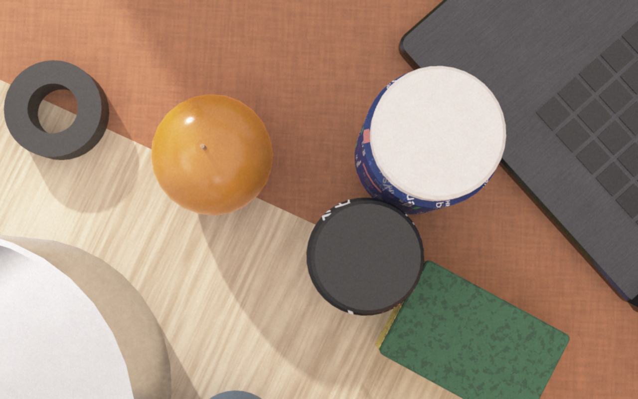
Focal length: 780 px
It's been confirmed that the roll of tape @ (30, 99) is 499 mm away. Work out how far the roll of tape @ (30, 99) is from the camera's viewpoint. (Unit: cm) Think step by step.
Depth: about 49.9 cm, as given
There's nothing to calculate: the depth is 49.9 cm.
